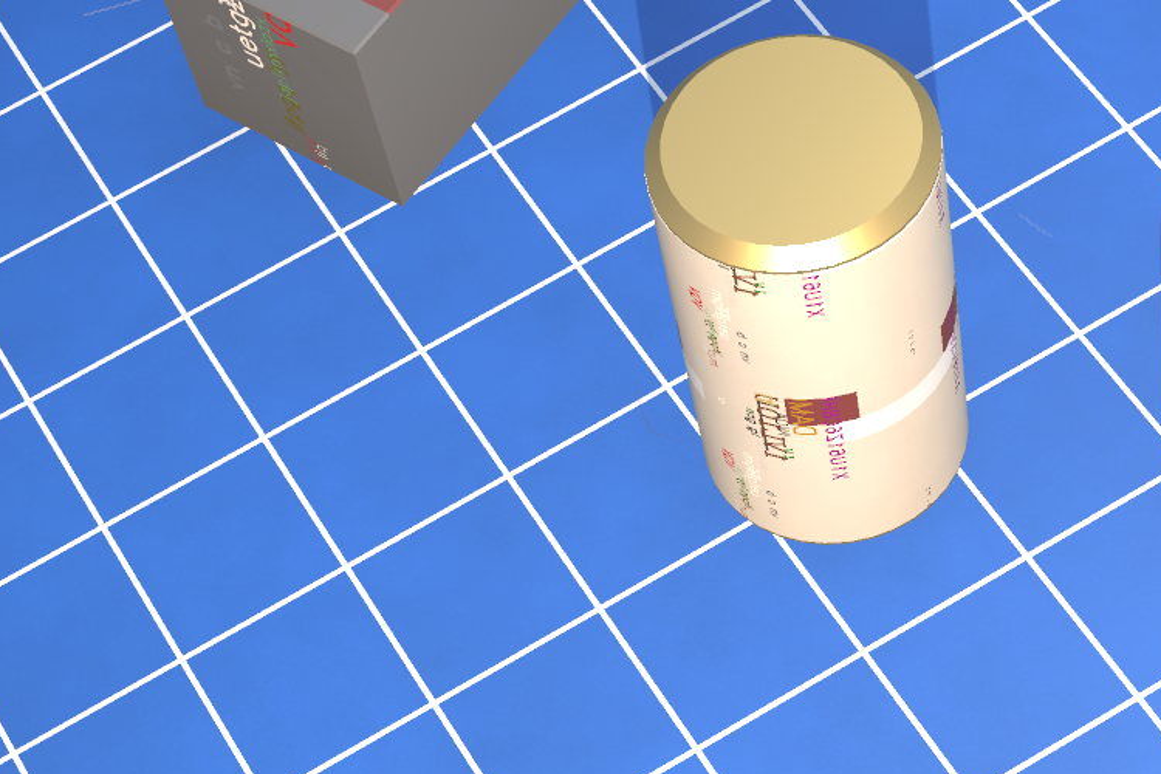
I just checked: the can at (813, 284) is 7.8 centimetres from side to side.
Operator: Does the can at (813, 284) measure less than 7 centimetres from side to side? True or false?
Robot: false
